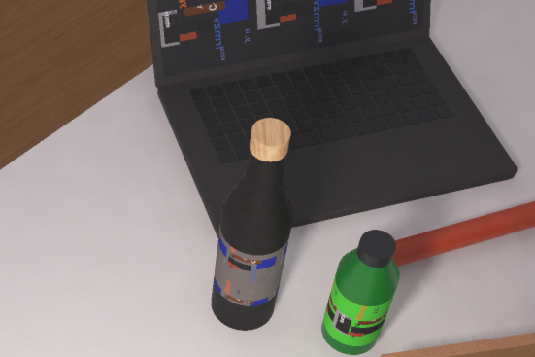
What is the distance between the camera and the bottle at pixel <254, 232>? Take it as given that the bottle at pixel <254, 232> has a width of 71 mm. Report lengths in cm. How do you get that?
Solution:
Actual size ≈ 7.1 cm, as given
Opposite edges: (222, 217), (289, 231)
Size in the image = √((289 - 222)² + (231 - 217)²) = 68 px
Focal length ≈ 1030 px
Depth = focal length · actual size / size in the image = 1030 · 7.1 / 68 = 107.5 cm
